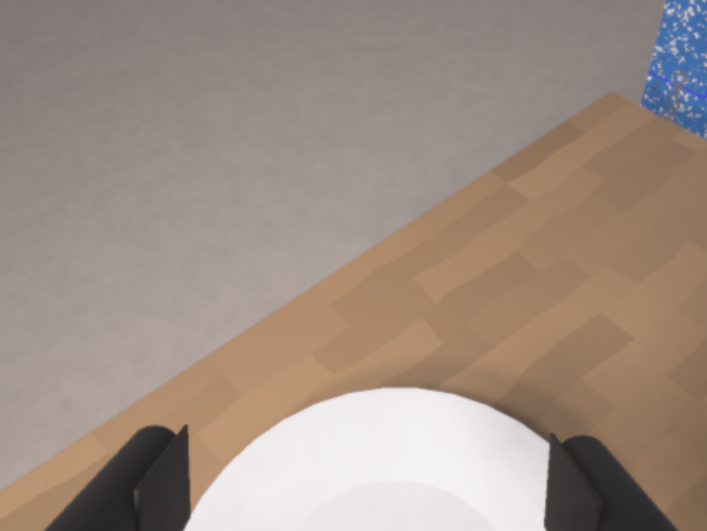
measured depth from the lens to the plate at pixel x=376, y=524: 36.5 cm.
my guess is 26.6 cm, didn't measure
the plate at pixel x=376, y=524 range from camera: 36.5 cm.
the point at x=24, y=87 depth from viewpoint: 245.7 cm.
